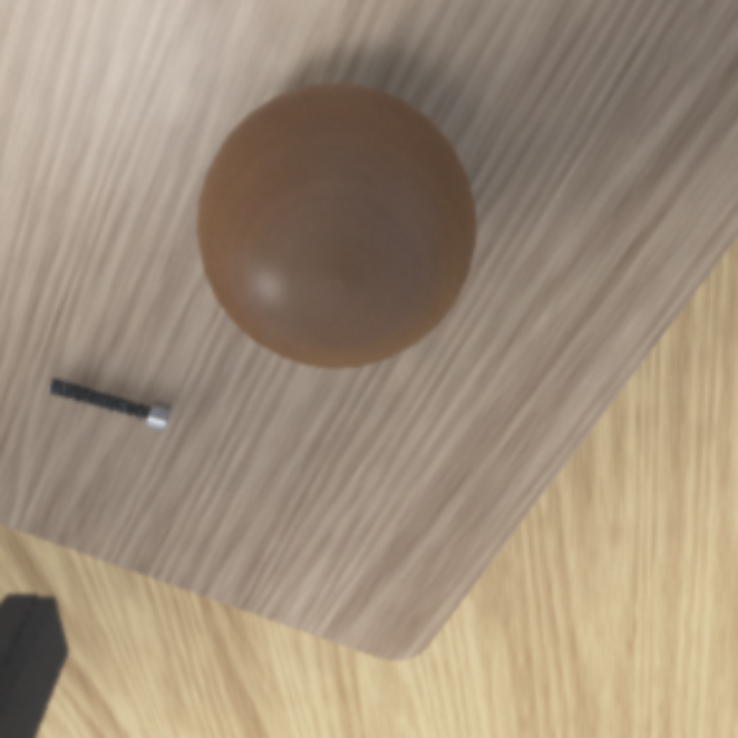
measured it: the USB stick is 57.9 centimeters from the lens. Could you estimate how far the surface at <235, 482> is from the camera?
25.9 centimeters

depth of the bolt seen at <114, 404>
23.9 centimeters

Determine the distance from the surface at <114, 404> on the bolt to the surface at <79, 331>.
2.1 centimeters

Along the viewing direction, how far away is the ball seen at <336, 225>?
16.4 centimeters

